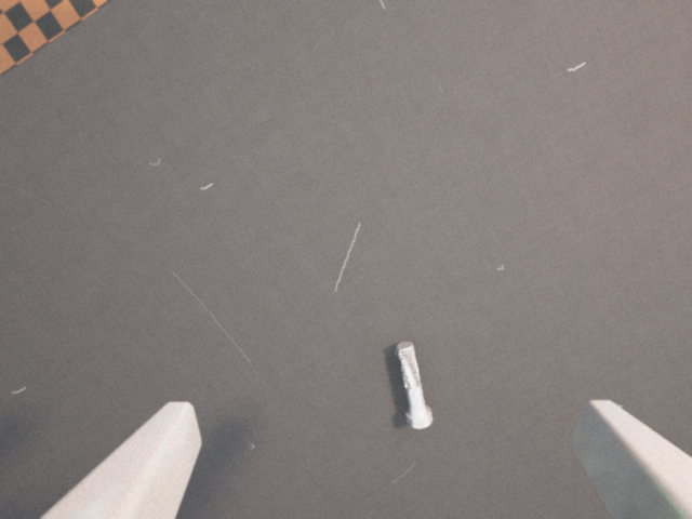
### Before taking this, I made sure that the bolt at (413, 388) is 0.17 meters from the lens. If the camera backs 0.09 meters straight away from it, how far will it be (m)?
0.26 meters.

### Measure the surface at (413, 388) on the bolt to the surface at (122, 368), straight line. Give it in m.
~0.132 meters.

